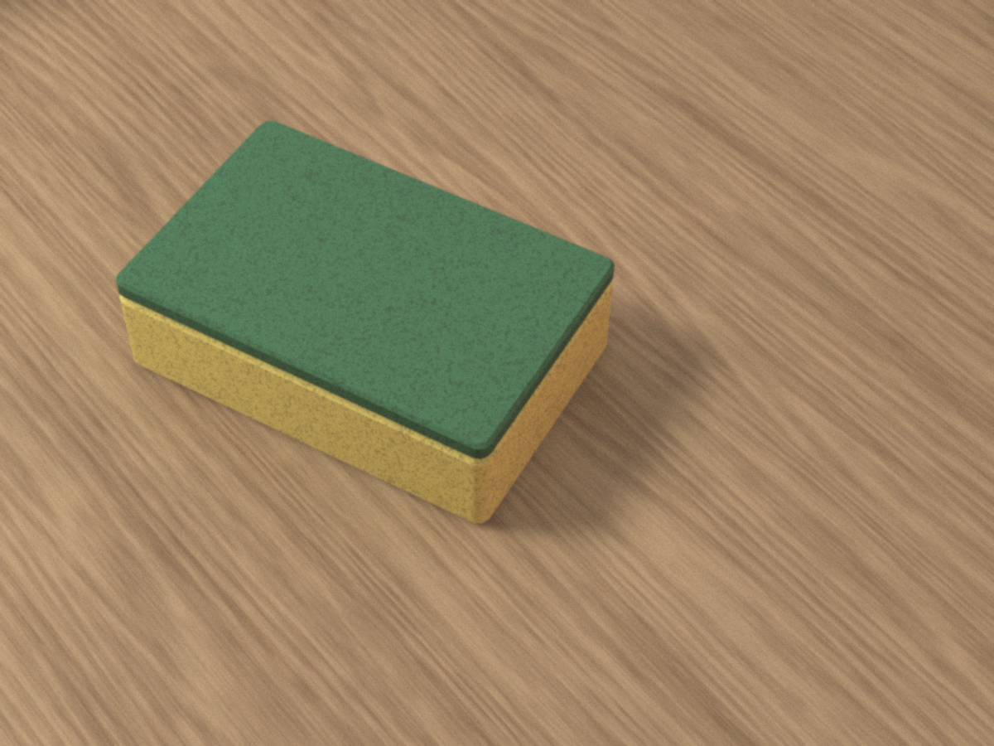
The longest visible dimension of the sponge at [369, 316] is 0.119 m.
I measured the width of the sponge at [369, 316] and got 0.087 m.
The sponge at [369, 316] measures 0.087 m across.
